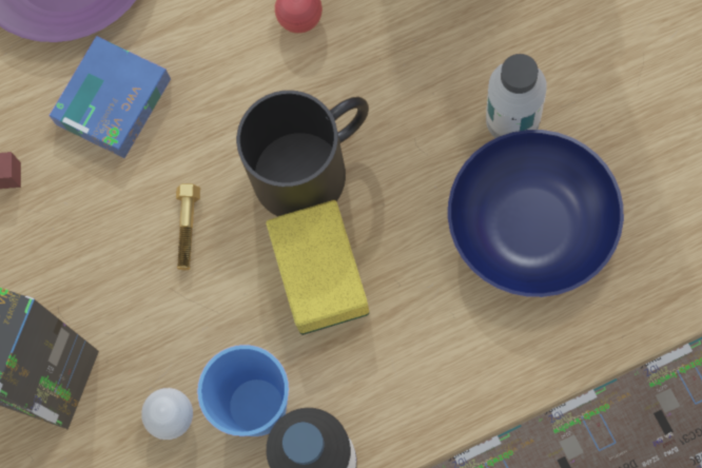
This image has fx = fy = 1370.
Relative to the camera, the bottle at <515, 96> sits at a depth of 112.2 centimeters.
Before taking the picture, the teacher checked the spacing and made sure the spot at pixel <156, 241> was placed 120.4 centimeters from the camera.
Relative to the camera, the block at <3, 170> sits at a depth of 120.1 centimeters.
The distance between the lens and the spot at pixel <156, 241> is 120.4 centimeters.
